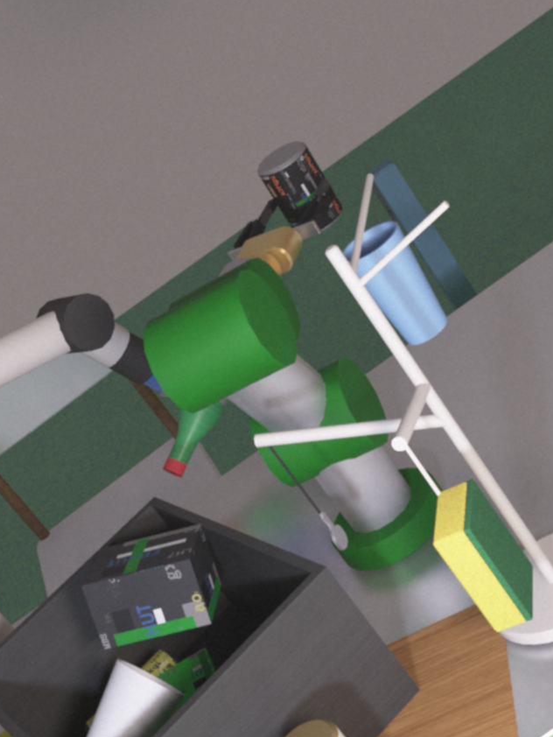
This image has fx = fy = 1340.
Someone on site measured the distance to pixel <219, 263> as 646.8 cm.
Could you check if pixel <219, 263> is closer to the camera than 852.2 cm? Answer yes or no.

yes

